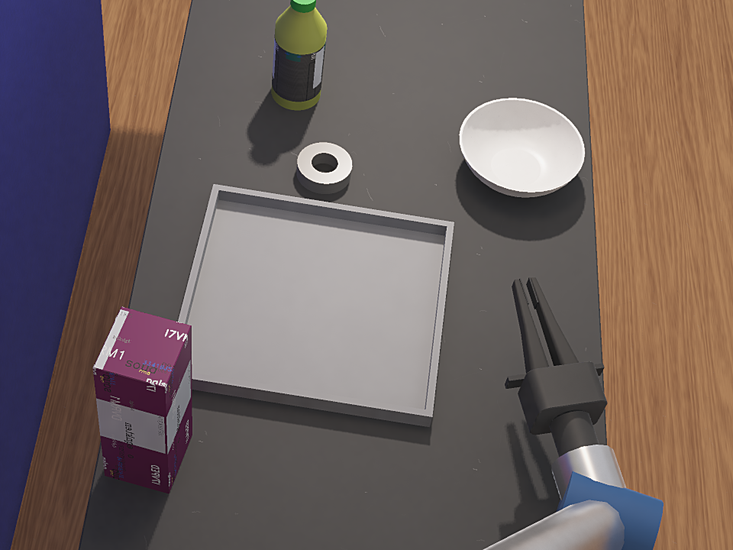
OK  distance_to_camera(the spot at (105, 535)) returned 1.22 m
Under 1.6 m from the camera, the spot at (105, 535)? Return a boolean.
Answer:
True
